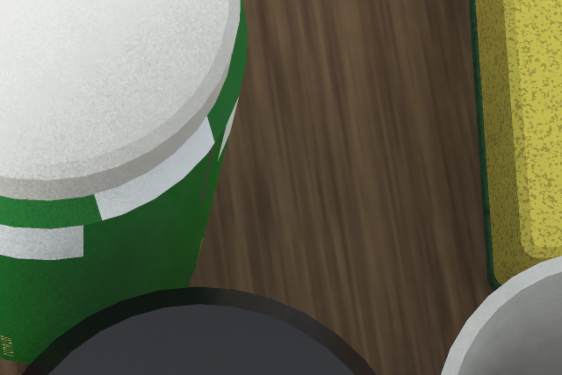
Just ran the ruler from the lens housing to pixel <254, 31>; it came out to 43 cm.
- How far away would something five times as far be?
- That would be 215 cm.
